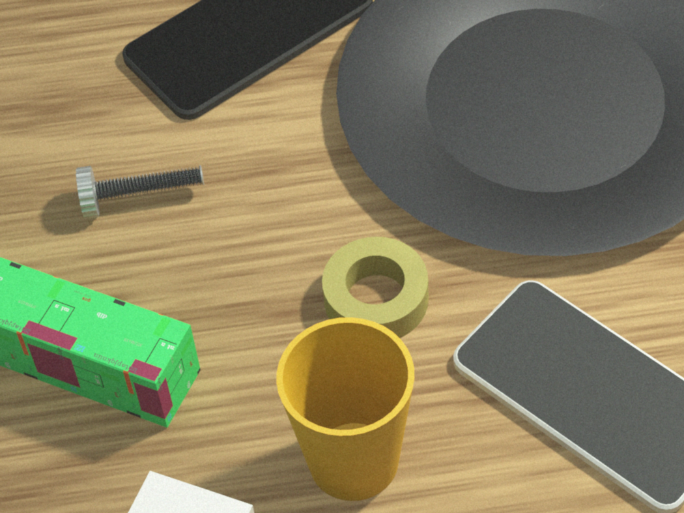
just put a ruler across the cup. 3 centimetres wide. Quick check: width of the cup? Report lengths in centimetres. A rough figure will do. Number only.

3

